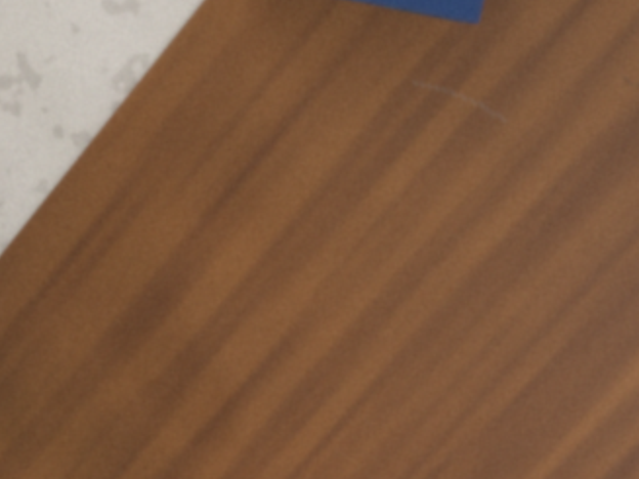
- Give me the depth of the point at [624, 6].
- 17.5cm
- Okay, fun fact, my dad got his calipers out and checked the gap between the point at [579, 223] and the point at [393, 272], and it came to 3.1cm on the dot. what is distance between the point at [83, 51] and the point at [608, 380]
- 10.1cm
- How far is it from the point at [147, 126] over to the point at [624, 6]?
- 7.7cm
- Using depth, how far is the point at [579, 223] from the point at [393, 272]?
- 3.1cm
